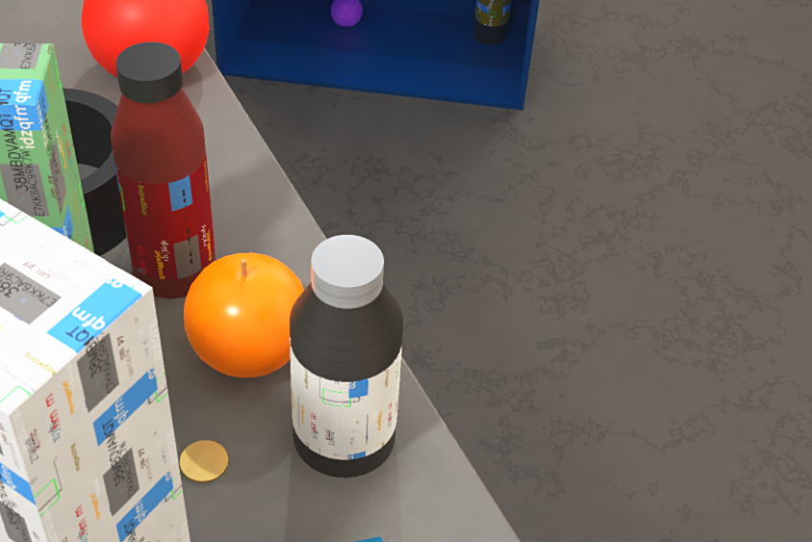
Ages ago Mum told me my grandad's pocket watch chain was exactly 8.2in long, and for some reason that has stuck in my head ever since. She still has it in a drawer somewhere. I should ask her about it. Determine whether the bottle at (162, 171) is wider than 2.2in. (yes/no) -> no
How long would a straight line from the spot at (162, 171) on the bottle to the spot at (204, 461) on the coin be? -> 5.5in
